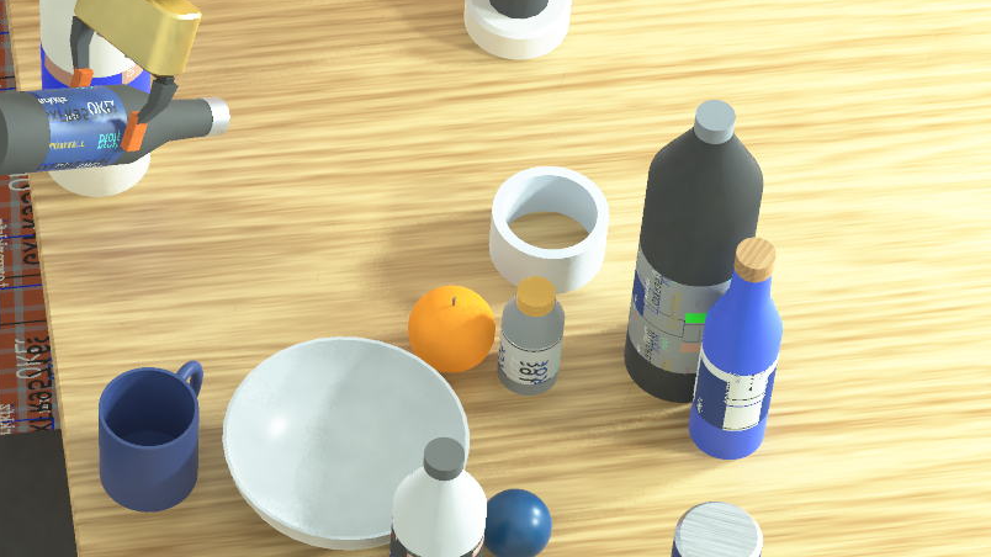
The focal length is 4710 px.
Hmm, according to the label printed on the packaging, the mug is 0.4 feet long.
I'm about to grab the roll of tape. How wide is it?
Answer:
0.3 feet.
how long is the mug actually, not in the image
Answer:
0.4 feet.
